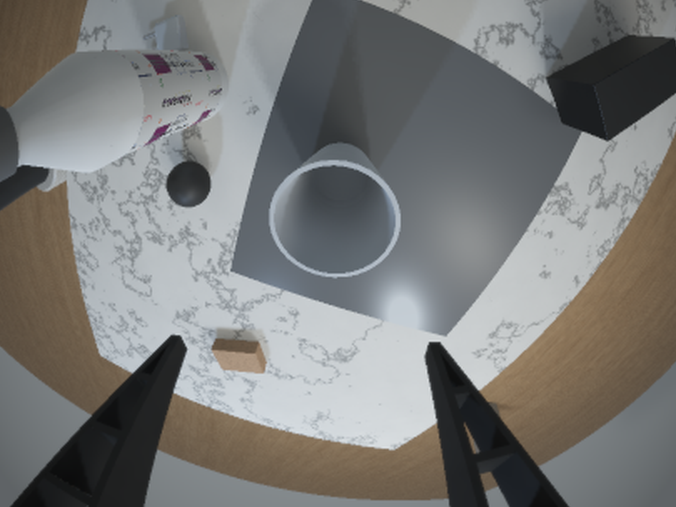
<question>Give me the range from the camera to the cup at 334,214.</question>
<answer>About 9.9 in.</answer>
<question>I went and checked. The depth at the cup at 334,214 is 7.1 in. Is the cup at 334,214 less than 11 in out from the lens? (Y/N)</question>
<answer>Y.</answer>
